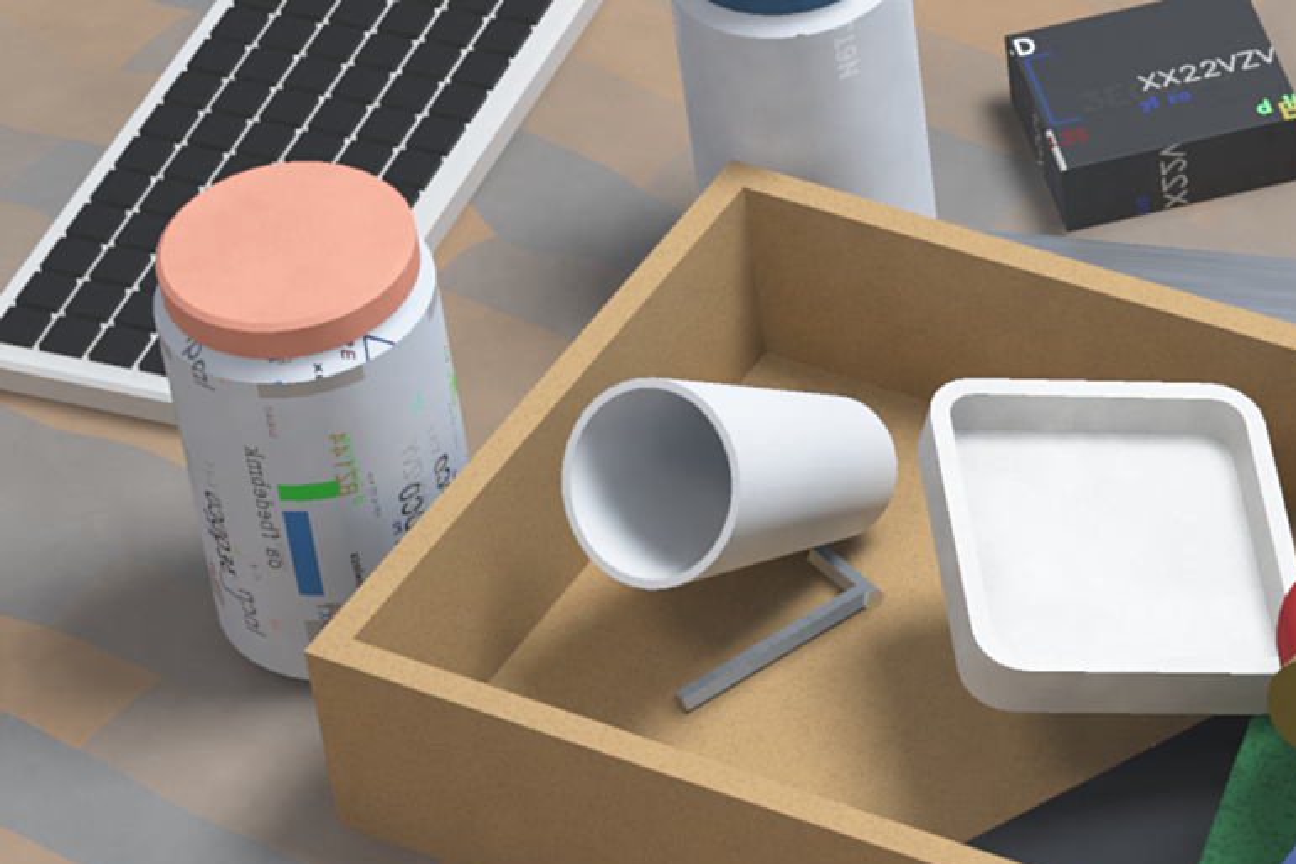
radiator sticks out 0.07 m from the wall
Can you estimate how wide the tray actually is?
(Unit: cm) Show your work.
Distance from the camera: about 214.5 cm
Edge pixels: (936, 544), (1294, 548)
Apparent span = sqrt((1294 - 936)^2 + (548 - 544)^2) = 358 px
Focal length: about 6950 px
True span = distance from the camera * apparent span / focal length = 214.5 * 358 / 6950 = 11.0 cm
